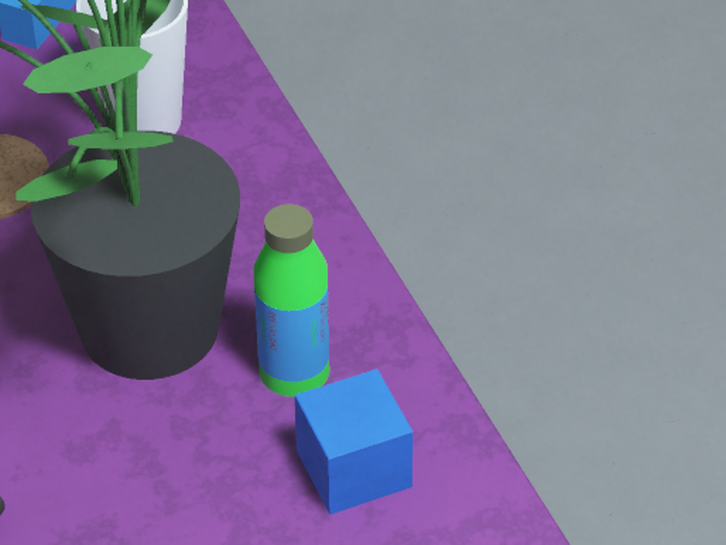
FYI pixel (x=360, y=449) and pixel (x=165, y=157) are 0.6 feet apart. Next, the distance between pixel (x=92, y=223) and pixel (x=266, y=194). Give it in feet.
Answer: Roughly 0.5 feet
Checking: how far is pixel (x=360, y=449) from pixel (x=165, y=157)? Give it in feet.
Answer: 0.6 feet
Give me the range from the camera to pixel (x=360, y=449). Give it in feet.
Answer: Roughly 3.4 feet
